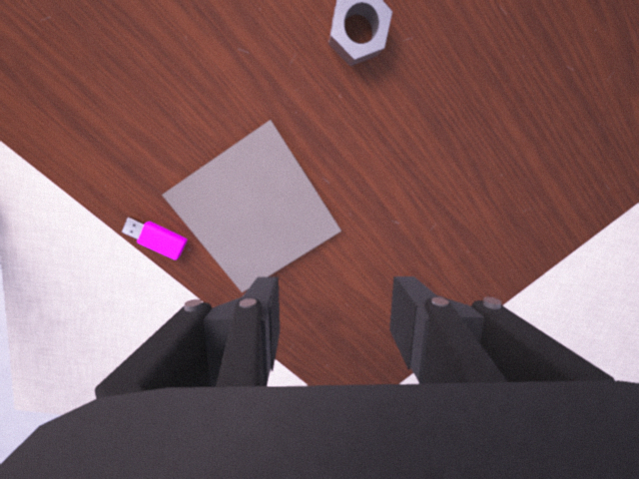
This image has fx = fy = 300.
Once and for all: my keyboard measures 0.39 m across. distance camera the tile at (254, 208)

~0.213 m

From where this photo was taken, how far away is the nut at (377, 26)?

~0.175 m

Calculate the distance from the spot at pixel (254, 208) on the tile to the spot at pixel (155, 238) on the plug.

~0.073 m

